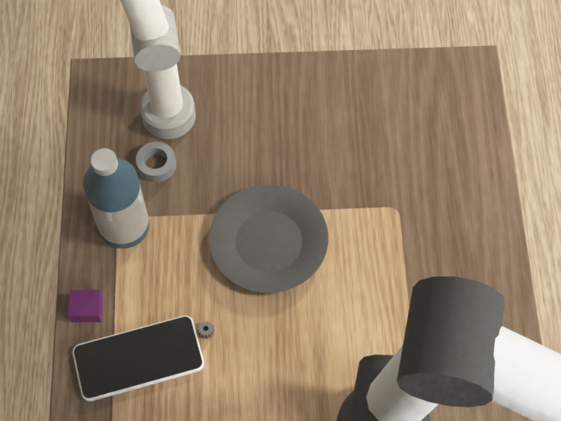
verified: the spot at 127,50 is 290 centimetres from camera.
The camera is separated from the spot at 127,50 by 290 centimetres.
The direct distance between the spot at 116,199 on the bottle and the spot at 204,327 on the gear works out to 24 centimetres.
